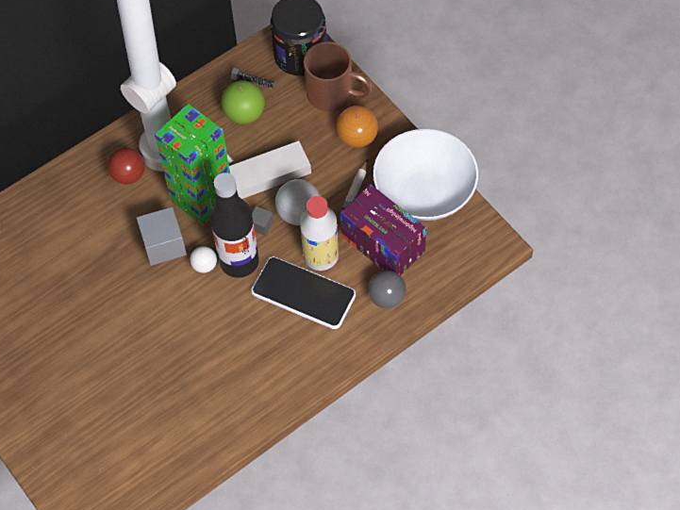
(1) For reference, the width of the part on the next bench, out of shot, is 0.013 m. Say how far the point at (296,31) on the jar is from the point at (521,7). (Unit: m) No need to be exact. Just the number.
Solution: 1.2
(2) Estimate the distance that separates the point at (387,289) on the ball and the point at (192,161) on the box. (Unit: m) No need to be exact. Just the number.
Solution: 0.3
